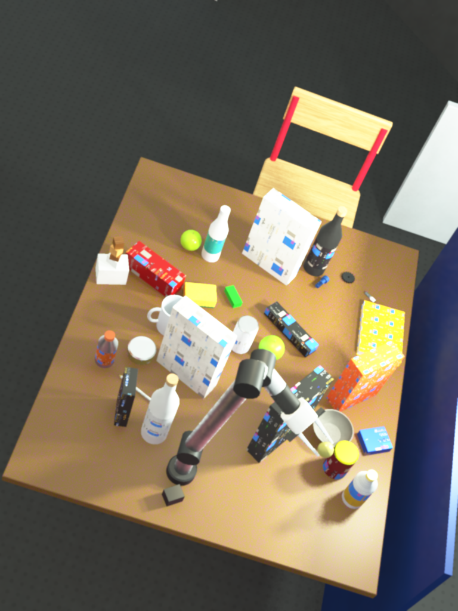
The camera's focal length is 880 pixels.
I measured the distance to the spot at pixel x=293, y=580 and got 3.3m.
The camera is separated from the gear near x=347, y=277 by 3.1m.
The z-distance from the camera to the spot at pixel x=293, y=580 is 3.3m.
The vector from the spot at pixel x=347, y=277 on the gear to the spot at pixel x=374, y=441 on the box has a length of 0.6m.
